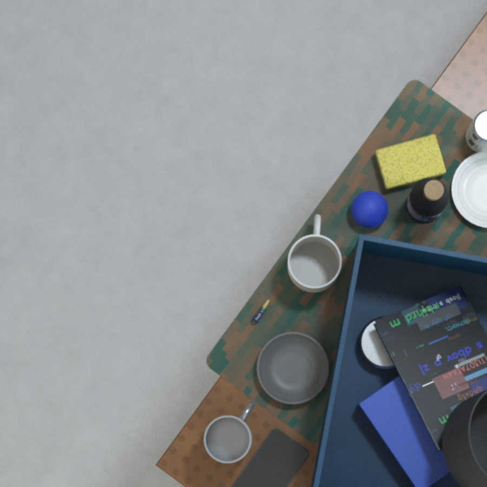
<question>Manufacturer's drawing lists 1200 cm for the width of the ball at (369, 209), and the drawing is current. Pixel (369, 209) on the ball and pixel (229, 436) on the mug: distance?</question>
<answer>43 cm</answer>
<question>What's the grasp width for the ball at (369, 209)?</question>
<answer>About 6 cm, going by the photo. Is 1200 cm a typo?</answer>
